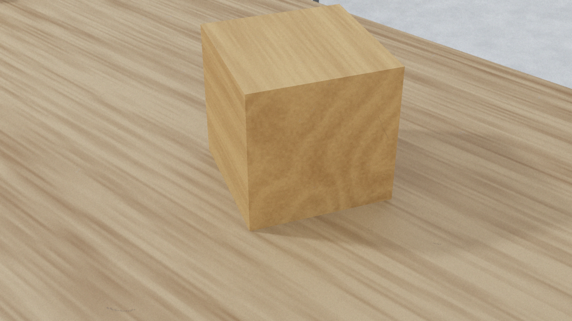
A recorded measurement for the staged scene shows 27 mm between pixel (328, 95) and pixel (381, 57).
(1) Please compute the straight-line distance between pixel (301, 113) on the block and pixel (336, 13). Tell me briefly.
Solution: I get 62 mm.
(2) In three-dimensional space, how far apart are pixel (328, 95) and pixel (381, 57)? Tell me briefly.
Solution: It's 27 mm, as stated.
